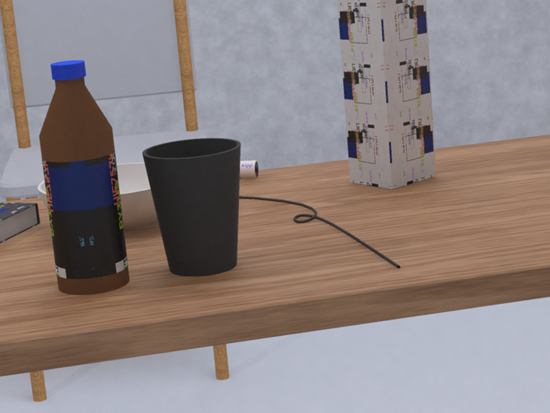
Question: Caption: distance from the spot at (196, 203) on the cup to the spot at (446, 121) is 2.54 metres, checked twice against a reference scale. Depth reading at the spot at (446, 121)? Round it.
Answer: 3.35 metres.

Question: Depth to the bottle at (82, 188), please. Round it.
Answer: 0.85 metres.

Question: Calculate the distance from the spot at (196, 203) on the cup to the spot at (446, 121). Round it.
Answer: 2.54 metres.

